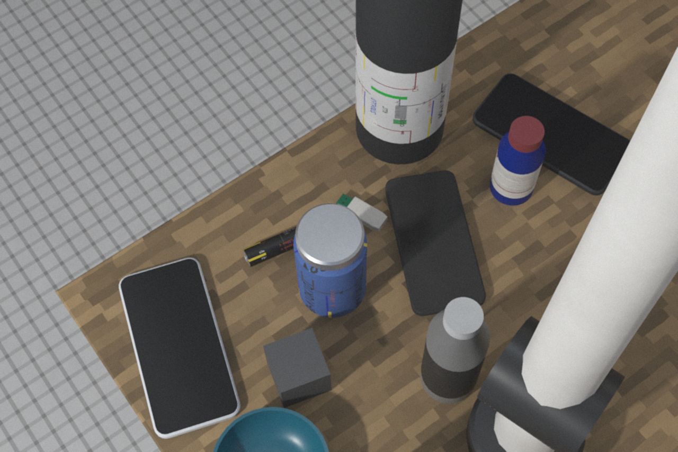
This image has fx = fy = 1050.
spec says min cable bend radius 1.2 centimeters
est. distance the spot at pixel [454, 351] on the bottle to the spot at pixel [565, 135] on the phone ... 31.2 centimeters
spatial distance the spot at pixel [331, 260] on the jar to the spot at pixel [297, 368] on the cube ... 10.4 centimeters
